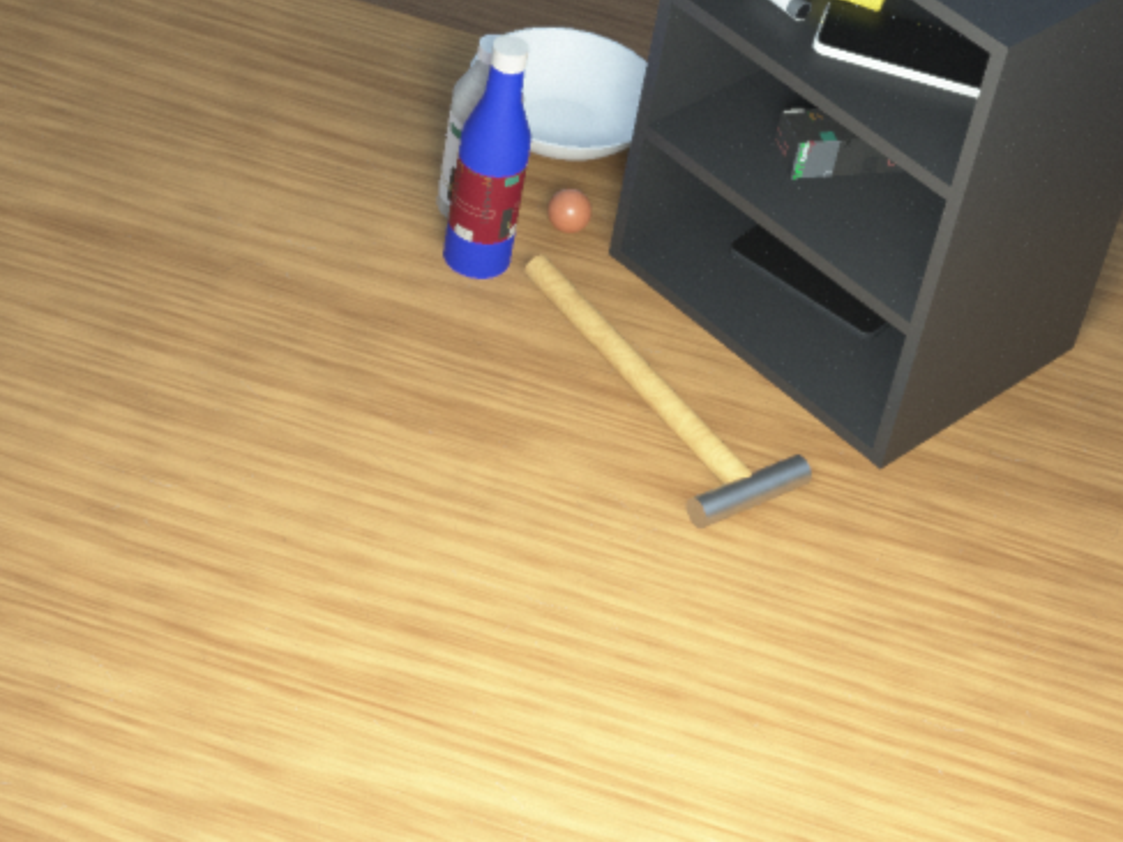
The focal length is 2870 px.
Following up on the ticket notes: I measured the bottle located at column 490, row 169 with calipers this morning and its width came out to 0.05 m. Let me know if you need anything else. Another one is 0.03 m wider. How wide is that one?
That comes to 0.08 m.
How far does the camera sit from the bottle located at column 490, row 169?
The range from the camera to the bottle located at column 490, row 169 is 2.14 m.
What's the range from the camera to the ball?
The z-distance from the camera to the ball is 2.25 m.
